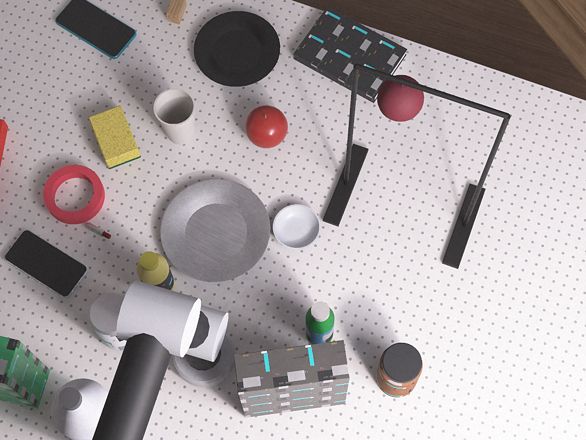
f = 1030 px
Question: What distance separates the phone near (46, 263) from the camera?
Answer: 1.82 m

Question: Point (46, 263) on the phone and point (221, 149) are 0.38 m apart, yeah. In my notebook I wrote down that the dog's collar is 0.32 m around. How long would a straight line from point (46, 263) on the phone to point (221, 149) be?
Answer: 0.38 m

